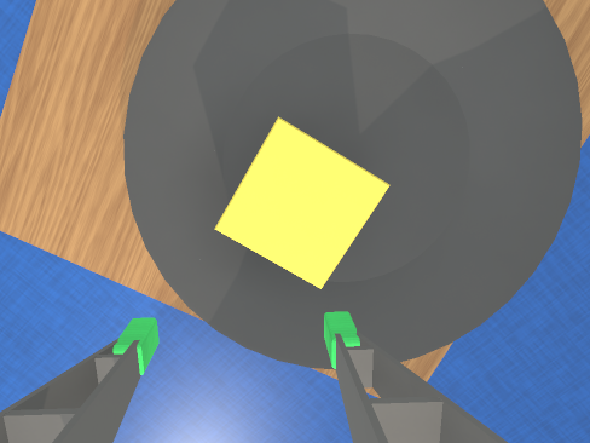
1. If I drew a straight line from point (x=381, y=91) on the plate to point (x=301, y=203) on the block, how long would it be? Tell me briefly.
84 mm or so.
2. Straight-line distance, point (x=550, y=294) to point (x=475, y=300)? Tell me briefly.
~54 mm
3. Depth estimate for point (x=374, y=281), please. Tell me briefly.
Depth: 232 mm.
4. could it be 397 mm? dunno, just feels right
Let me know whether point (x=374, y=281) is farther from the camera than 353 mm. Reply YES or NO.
NO
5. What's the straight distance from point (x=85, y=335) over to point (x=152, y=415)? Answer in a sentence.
It's about 68 mm.
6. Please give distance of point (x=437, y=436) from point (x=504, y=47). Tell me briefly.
Roughly 187 mm in a straight line.
